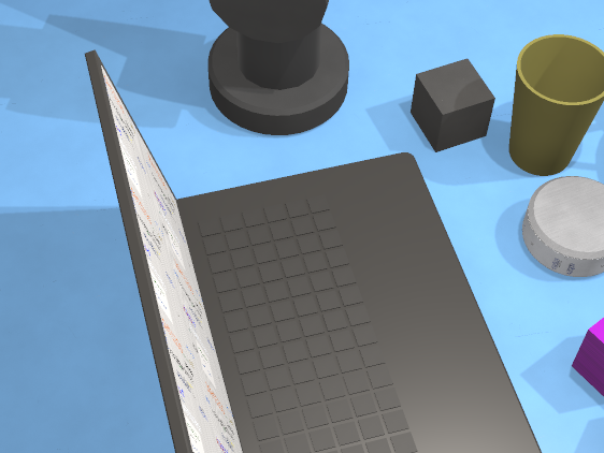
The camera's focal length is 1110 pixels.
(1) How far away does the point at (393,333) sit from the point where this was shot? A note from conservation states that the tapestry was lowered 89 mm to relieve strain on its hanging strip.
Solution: 874 mm
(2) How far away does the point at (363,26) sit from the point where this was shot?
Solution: 1087 mm
